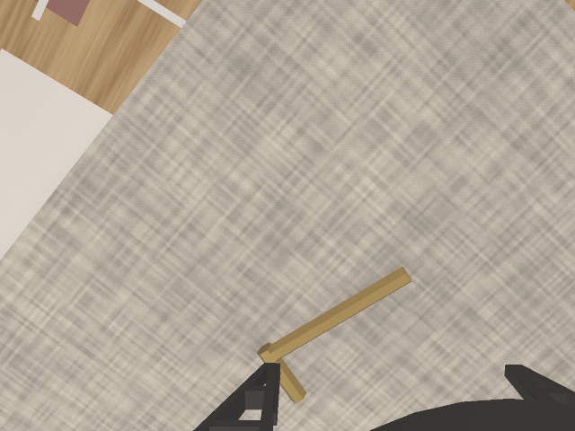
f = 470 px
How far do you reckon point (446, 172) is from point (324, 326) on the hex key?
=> approximately 0.077 m
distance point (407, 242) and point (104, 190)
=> approximately 0.121 m
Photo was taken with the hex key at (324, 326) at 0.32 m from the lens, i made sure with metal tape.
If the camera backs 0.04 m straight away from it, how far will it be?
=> 0.36 m
